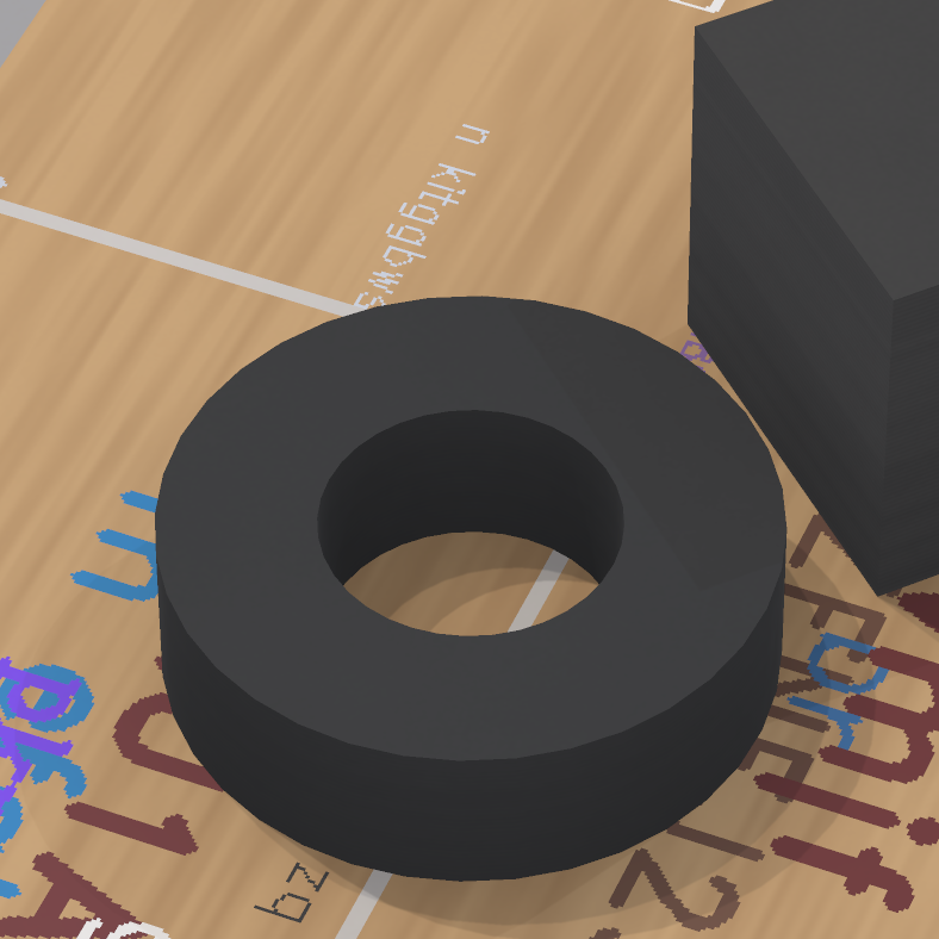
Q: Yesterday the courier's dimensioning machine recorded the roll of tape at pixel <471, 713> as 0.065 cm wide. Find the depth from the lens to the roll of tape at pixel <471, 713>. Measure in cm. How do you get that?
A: 0.065 cm can't be right, so I'll go by the picture.
True size ≈ 6.5 cm
Opposite edges: (159, 601), (784, 575)
Apparent size = √((784 − 159)² + (601 − 575)²) = 626 px
Focal length ≈ 7210 px
Distance = focal length × true size ÷ apparent size = 7210 × 6.5 ÷ 626 = 74.9 cm
